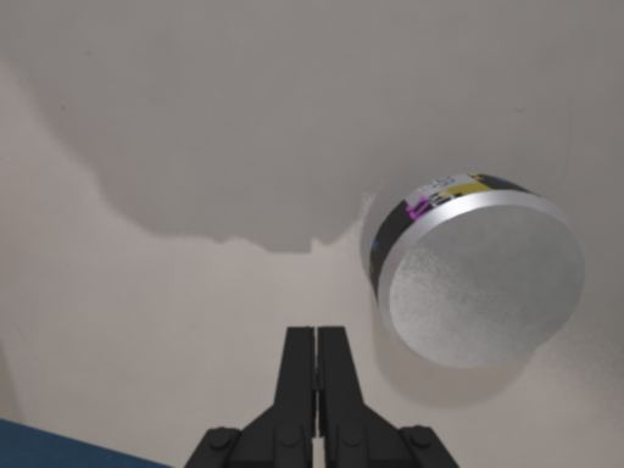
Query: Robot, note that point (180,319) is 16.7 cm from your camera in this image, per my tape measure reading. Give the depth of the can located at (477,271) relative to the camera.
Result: 11.9 cm
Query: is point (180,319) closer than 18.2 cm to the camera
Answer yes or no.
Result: Yes
